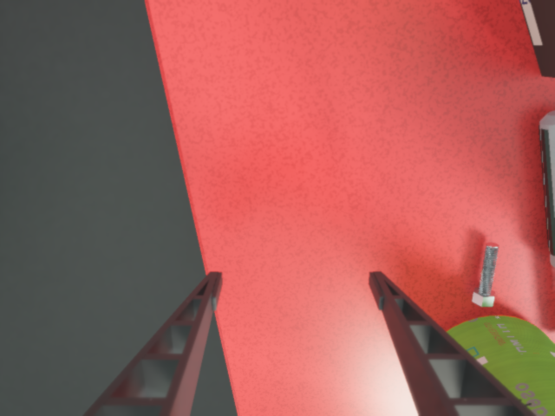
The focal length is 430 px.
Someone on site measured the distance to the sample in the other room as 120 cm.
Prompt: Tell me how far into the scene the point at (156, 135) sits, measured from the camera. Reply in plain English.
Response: About 106.5 cm.

